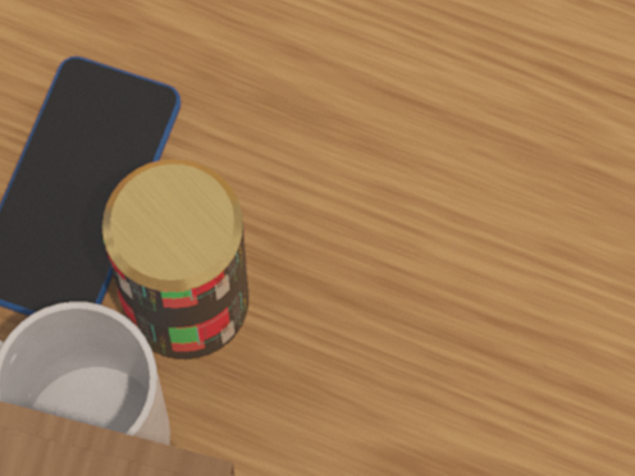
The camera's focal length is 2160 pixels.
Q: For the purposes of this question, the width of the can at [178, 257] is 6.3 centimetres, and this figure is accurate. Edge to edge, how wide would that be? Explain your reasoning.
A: True size = 6.3 cm, as given
There's nothing to calculate: the width is 6.3 cm.
